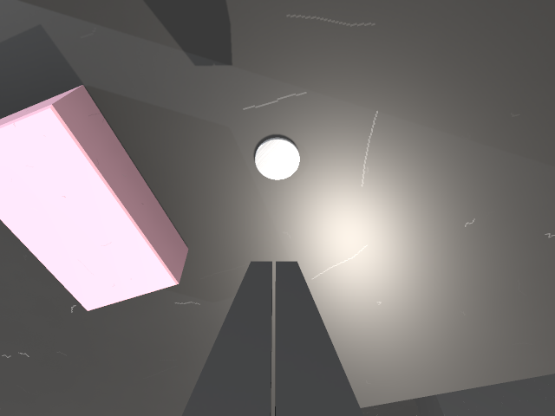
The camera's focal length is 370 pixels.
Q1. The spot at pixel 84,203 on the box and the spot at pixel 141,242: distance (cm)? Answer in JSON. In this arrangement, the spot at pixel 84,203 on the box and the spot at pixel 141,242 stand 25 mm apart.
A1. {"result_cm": 2.5}

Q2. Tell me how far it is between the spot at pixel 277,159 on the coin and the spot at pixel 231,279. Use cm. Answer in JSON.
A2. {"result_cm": 7.3}

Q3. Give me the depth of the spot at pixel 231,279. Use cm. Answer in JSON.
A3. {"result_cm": 19}

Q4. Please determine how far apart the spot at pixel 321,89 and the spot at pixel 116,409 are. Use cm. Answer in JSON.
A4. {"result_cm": 25}

